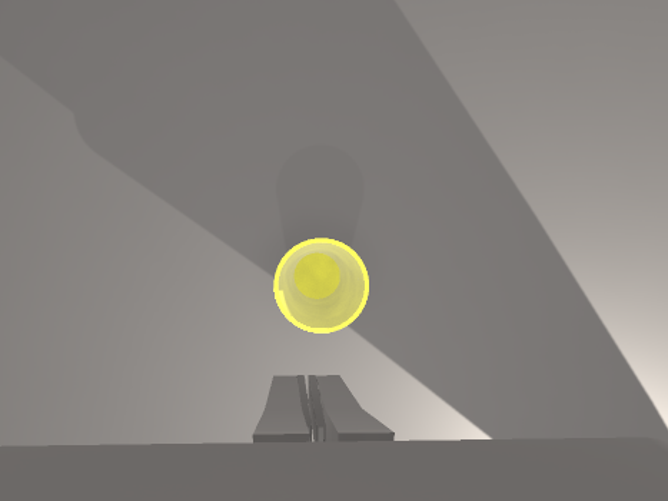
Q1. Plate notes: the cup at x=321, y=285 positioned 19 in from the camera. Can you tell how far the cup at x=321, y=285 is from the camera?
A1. 19 in

